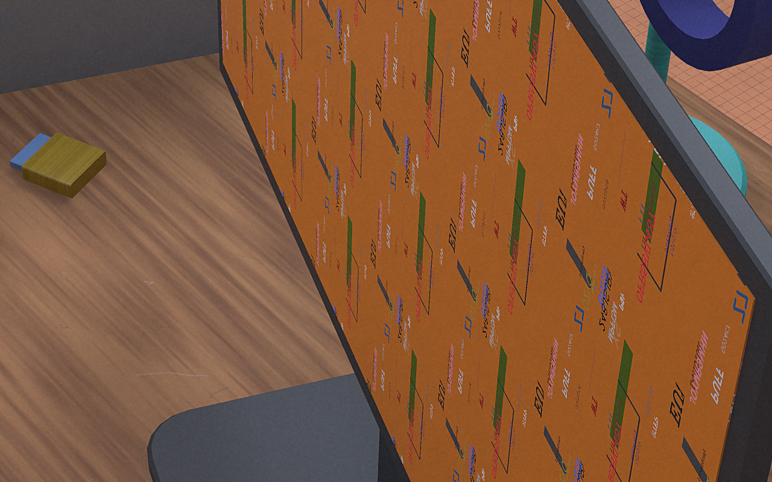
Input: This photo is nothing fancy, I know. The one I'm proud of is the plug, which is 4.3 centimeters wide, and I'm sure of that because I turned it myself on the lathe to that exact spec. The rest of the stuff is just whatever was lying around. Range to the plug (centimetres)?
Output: ~108.6 centimeters
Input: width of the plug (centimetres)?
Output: 4.3 centimeters
